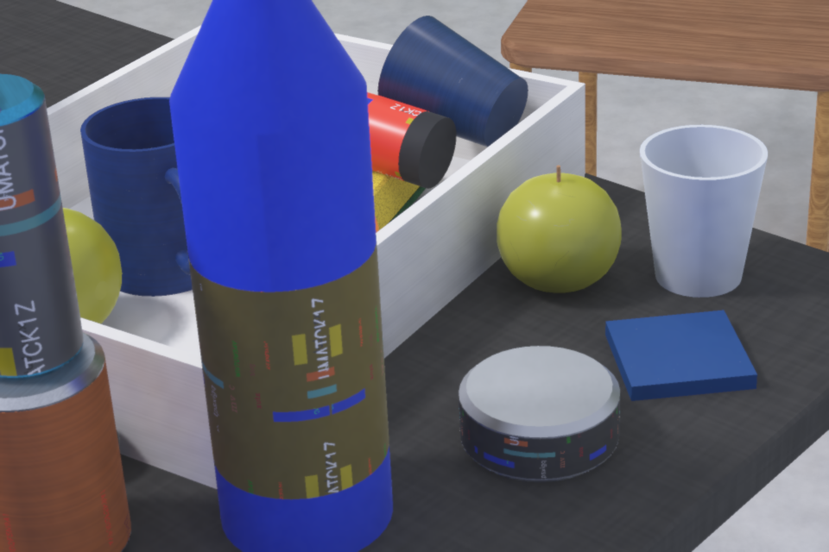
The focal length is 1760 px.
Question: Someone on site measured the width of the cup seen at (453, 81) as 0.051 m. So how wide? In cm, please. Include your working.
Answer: Physical size = 5.1 cm (your figure)
No estimate is needed, so the answer is 5.1 cm.
